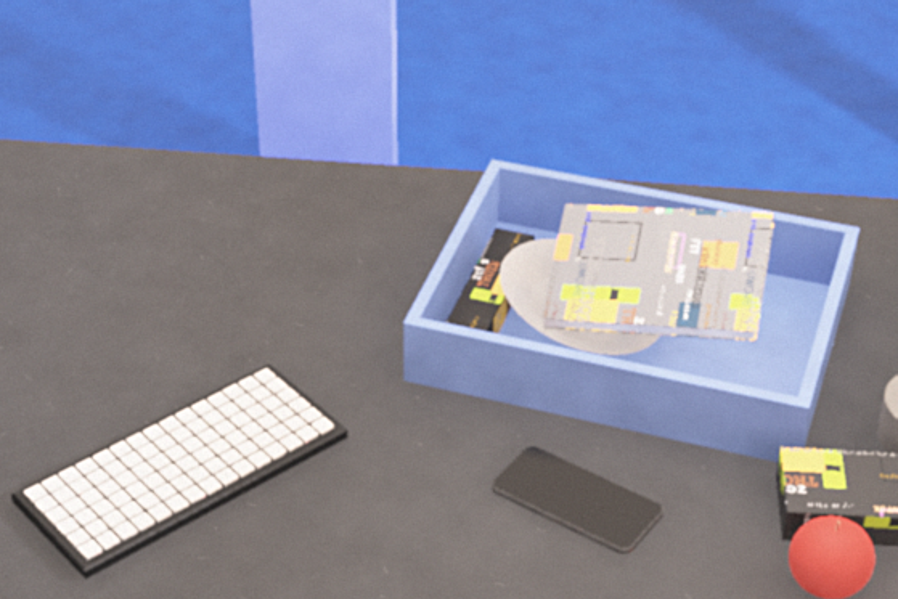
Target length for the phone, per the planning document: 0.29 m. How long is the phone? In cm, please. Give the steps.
Depth: about 184.3 cm
Edges: (507, 465), (646, 532)
Apparent span = sqrt((646 - 507)^2 + (532 - 465)^2) = 154 px
Focal length: about 1960 px
Real span = depth * apparent span / focal length = 184.3 * 154 / 1960 = 14.5 cm
